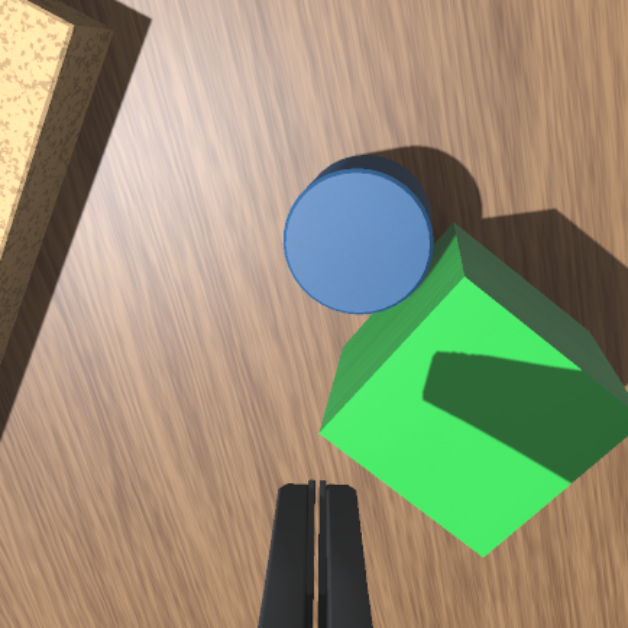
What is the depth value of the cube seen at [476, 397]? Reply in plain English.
Its depth is about 14.1 cm.
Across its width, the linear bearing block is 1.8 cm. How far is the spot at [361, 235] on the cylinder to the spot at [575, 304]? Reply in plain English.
The distance is about 6.7 cm.
